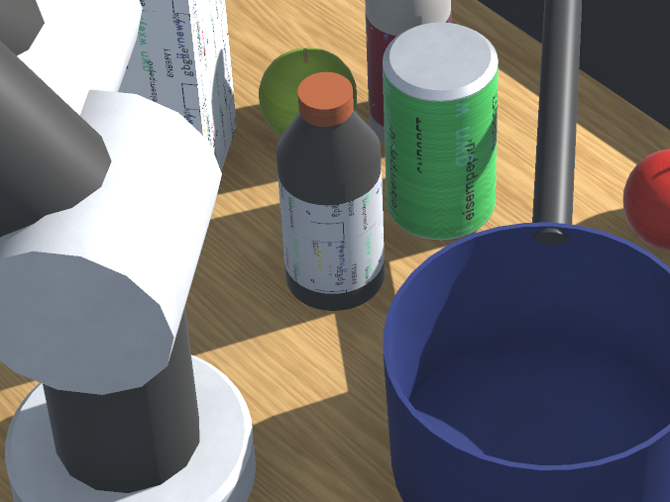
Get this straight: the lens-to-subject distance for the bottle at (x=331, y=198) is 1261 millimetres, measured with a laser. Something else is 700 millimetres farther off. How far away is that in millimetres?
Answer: 1961 millimetres
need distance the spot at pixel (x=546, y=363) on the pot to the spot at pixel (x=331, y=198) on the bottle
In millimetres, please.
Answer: 156 millimetres
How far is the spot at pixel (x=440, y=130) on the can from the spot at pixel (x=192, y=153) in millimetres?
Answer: 219 millimetres
